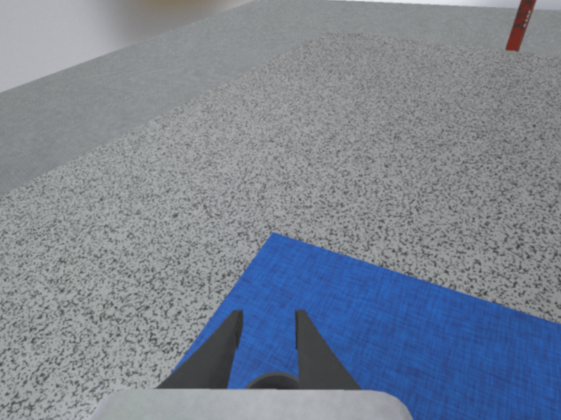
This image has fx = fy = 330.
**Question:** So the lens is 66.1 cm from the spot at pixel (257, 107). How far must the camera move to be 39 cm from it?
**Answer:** 27.1 cm

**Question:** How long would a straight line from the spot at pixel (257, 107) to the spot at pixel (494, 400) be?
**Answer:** 57.8 cm

